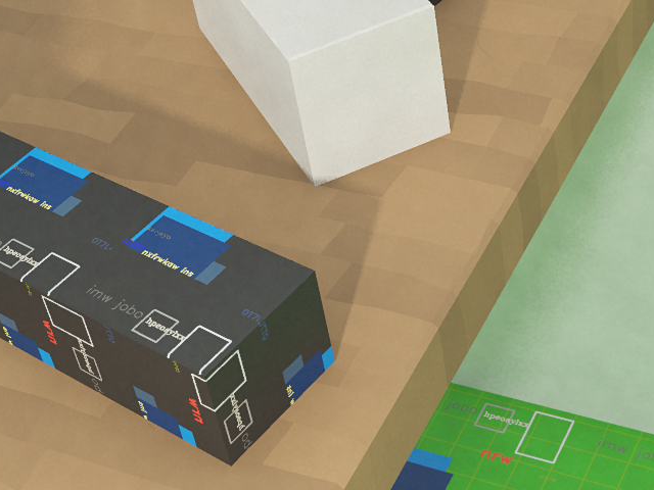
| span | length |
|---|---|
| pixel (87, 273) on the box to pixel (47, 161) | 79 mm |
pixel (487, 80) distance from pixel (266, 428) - 233 mm
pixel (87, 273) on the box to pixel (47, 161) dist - 79 mm
